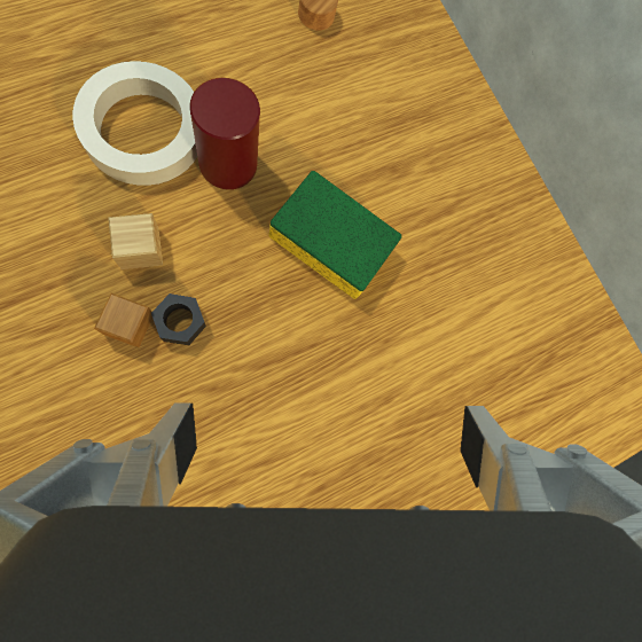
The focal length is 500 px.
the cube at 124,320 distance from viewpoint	40.6 cm
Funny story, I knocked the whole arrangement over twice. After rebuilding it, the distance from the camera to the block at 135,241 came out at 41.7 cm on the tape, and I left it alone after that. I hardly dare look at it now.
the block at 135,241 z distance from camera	41.7 cm
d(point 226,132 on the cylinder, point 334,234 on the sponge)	12.3 cm
